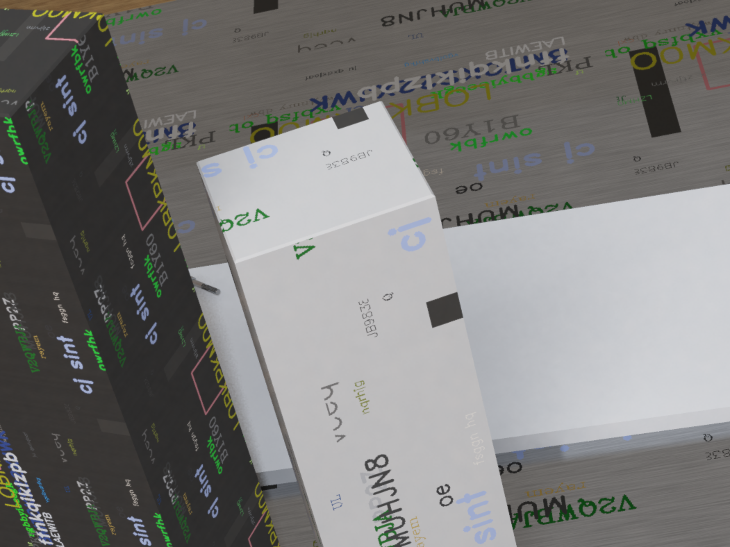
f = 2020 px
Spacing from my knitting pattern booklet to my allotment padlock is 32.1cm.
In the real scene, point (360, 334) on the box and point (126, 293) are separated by 10cm, point to point.
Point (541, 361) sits 88.1cm from the camera.
